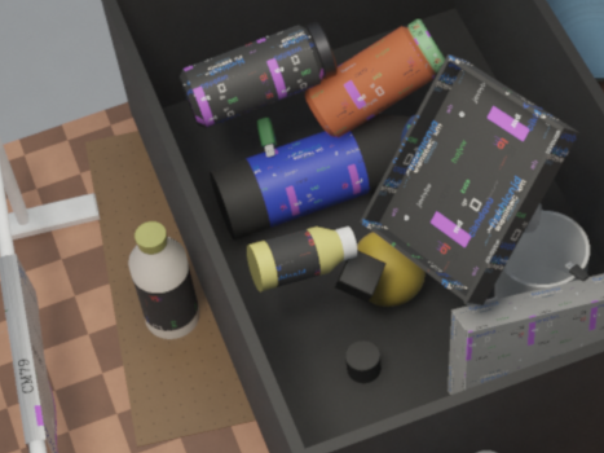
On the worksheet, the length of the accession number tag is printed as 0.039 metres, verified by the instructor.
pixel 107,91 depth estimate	3.1 metres
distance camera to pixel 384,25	2 metres
